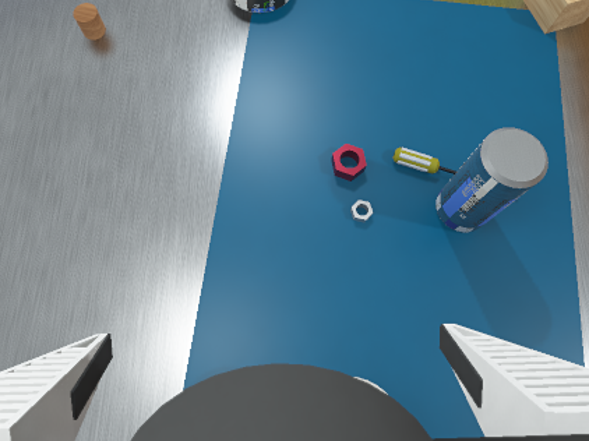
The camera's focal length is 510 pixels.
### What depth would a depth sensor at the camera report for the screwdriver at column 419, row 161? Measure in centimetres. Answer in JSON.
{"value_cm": 53.3}

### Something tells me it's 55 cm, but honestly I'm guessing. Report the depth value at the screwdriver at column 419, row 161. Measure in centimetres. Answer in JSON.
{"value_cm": 53.3}

